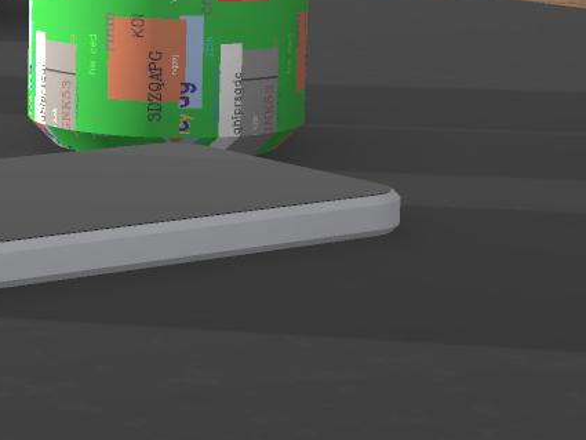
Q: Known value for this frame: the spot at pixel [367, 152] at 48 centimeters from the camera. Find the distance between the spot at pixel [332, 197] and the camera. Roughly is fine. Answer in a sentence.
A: That's 39 centimeters.
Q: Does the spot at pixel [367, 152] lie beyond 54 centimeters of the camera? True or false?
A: false
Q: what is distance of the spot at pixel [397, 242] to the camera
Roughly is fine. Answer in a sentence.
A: That's 39 centimeters.
